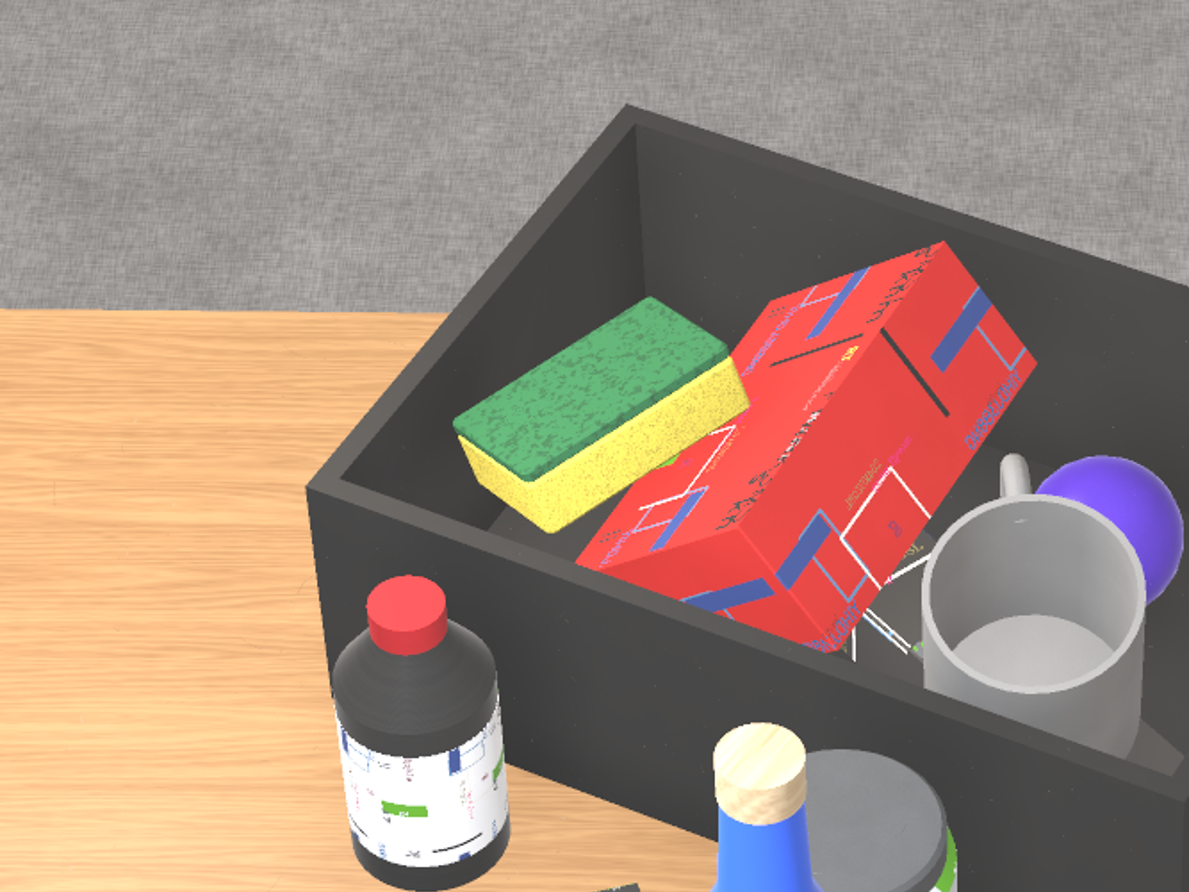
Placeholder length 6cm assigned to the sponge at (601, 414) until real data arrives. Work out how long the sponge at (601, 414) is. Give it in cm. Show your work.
Distance from the camera ≈ 214.2 cm
Opposite edges: (486, 487), (719, 340)
Size in the image = √((719 − 486)² + (487 − 340)²) = 275 px
Focal length ≈ 5350 px
True size = distance from the camera × size in the image / focal length = 214.2 × 275 / 5350 = 11.0 cm
